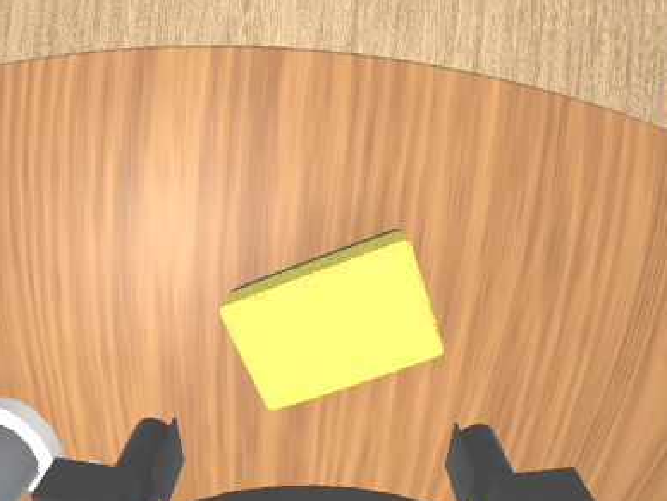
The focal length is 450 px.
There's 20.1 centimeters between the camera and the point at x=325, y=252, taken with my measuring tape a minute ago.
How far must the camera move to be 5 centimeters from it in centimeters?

15.1 centimeters.

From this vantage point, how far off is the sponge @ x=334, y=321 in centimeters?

Roughly 18.1 centimeters.

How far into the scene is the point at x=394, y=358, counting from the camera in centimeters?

Roughly 18.5 centimeters.

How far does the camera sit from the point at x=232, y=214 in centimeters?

Roughly 19.7 centimeters.

